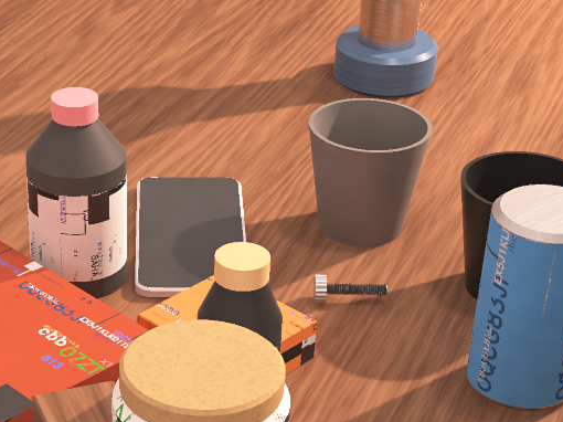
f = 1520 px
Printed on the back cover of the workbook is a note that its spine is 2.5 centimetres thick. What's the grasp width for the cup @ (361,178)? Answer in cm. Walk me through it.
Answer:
Depth ≈ 104.7 cm
Edges: (314, 172), (418, 172)
Size in pixels = 418 - 314 = 104 px
True size = depth * size in pixels / focal length = 104.7 * 104 / 1520 = 7.2 cm
